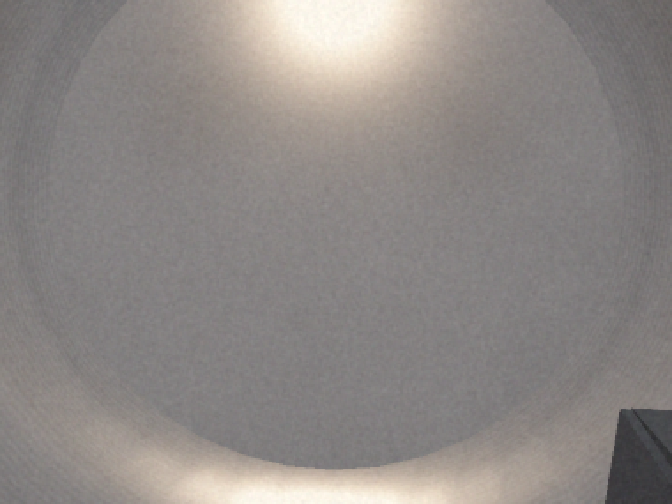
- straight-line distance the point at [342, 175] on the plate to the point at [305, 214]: 1.1 cm
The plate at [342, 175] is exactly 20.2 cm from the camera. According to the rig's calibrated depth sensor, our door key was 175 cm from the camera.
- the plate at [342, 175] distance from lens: 20.2 cm
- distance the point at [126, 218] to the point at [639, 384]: 11.3 cm
